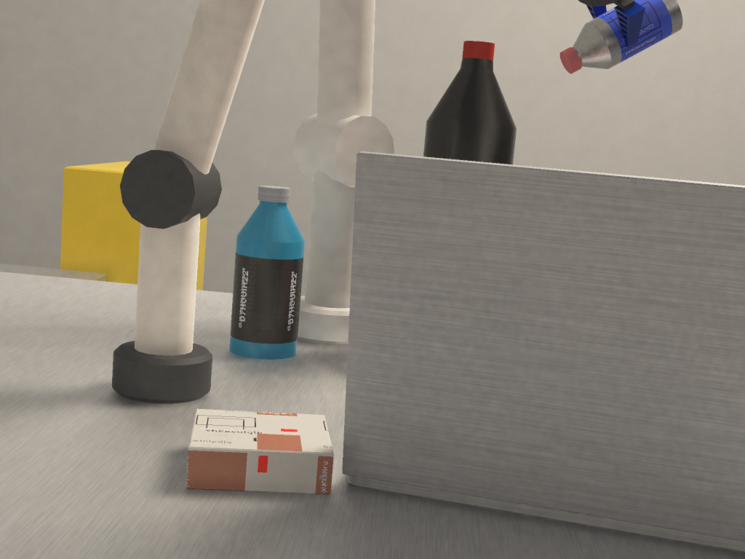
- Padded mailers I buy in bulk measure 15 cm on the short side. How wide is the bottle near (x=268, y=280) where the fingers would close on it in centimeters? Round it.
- 6 cm
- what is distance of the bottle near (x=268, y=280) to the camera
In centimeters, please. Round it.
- 95 cm
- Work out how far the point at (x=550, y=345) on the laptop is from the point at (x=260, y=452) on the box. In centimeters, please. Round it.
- 18 cm
